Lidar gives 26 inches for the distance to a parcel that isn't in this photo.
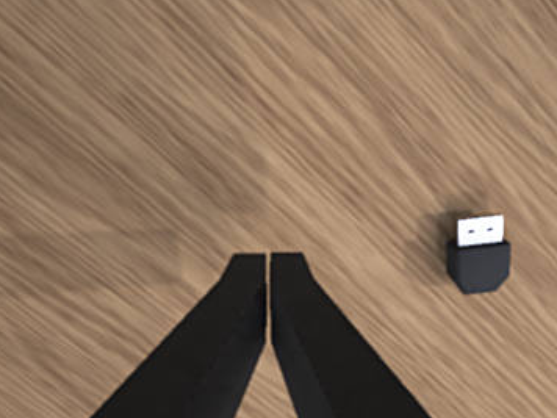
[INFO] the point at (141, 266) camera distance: 6.3 inches.
